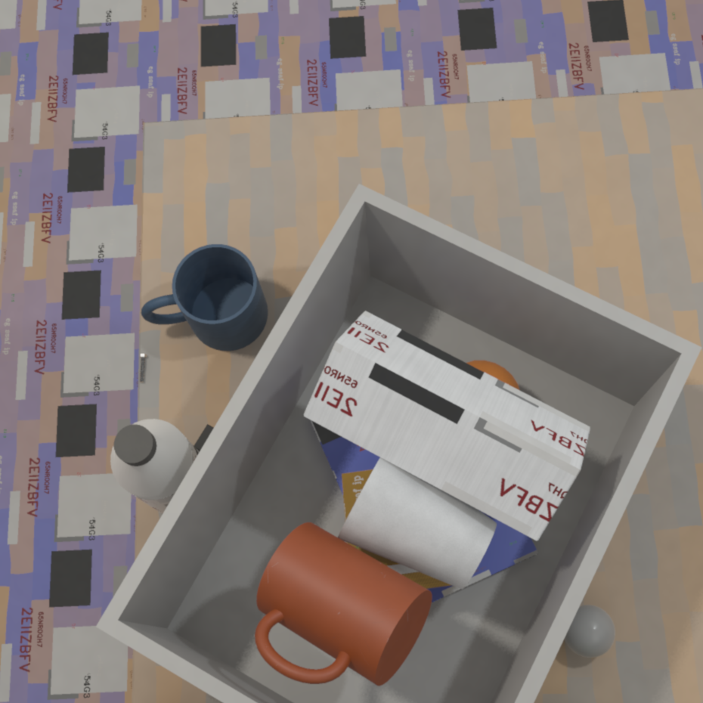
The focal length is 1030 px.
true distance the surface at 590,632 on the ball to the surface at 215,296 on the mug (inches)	18
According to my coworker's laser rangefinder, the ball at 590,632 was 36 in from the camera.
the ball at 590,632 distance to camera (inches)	36
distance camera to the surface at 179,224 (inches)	43
